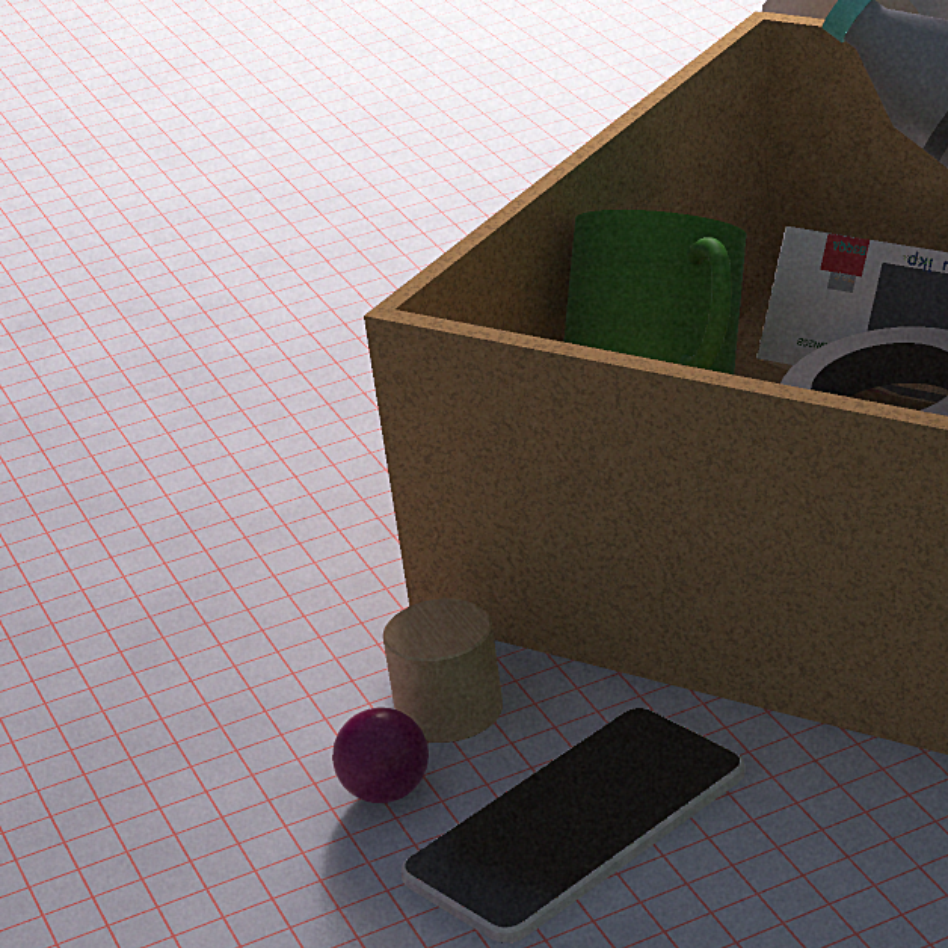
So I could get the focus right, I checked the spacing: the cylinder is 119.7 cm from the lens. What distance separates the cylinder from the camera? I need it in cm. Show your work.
Distance = 119.7 cm (given)
No estimate is needed, so the answer is 119.7 cm.
